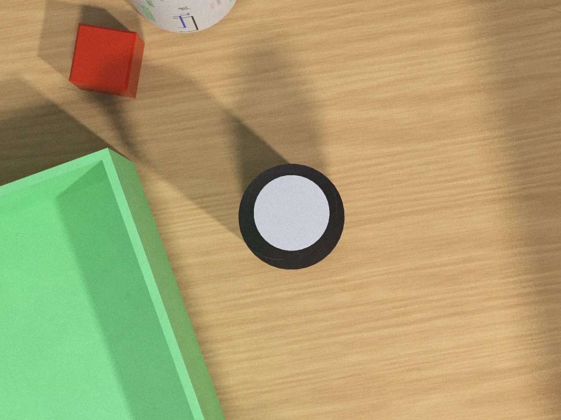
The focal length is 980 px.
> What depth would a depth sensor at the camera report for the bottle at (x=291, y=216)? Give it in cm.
About 39 centimetres.
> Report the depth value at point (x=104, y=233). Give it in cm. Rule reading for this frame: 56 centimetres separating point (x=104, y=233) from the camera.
56 centimetres.
